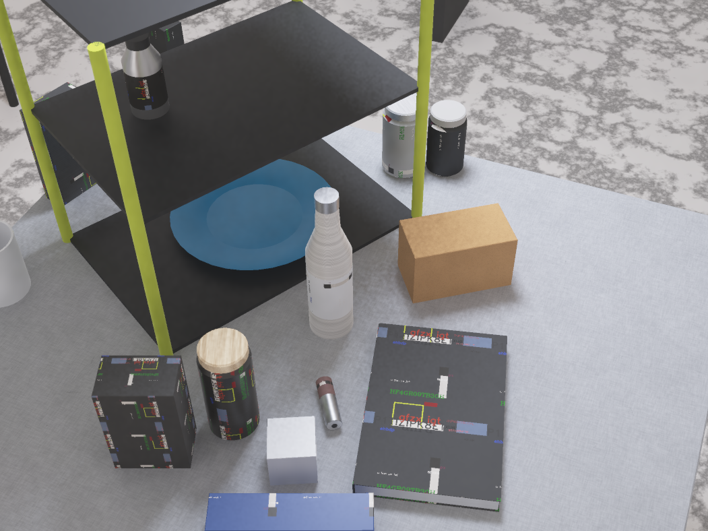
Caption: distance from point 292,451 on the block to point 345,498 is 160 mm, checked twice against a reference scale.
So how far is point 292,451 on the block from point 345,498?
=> 160 mm
